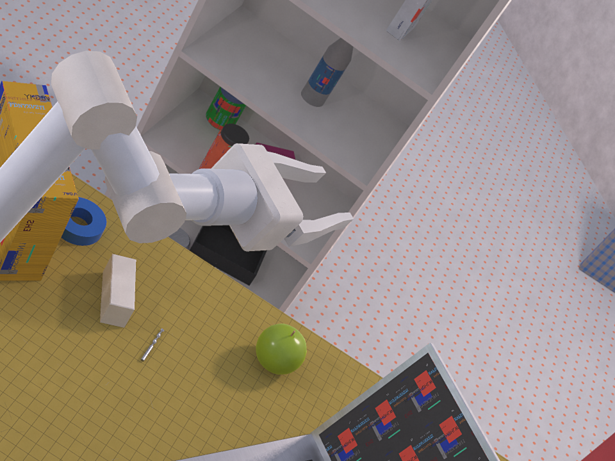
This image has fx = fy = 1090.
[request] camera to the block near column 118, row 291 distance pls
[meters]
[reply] 1.381 m
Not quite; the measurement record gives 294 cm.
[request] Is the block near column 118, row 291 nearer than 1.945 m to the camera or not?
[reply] No
